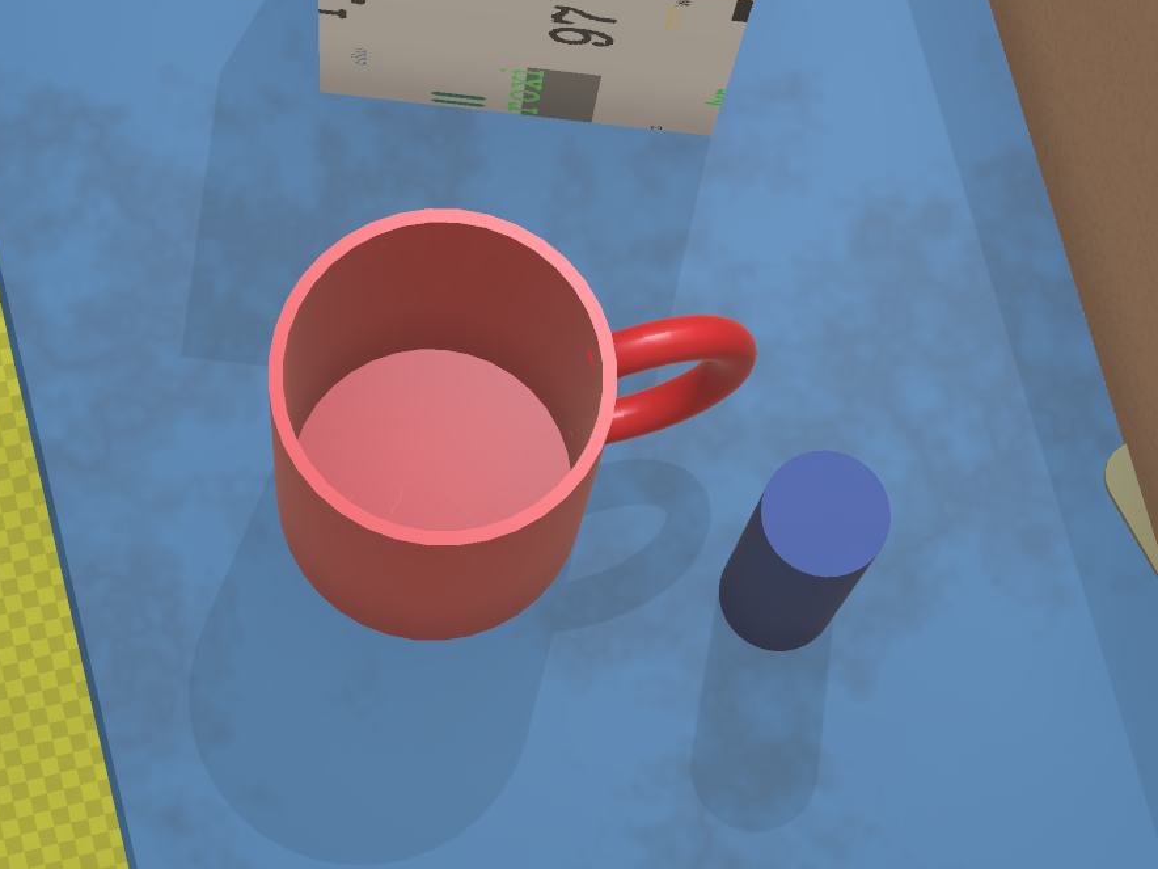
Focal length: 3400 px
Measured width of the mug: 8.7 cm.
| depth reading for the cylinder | 79.9 cm |
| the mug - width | 8.7 cm |
